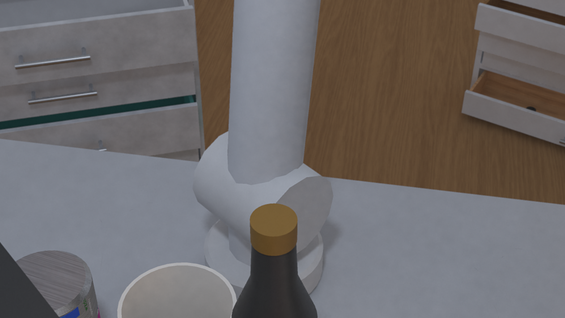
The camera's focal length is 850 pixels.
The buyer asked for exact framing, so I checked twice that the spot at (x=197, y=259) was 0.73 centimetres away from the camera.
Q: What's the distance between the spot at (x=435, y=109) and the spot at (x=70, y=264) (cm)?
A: About 185.5 centimetres.
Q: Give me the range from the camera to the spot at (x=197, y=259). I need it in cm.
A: That 0.73 centimetres doesn't fit this picture. I'd estimate 82.7 centimetres.
